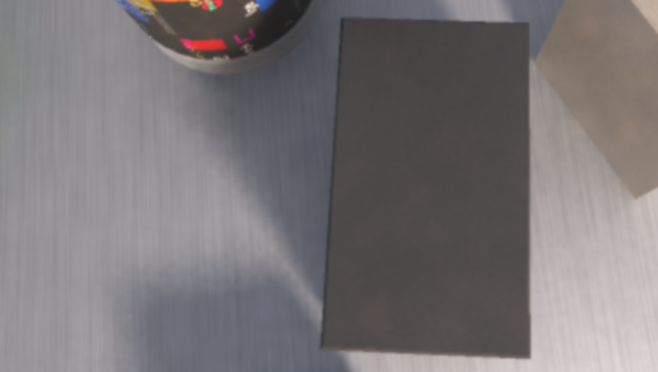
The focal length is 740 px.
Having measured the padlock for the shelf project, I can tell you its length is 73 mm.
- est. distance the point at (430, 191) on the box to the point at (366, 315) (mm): 32
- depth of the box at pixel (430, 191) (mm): 173
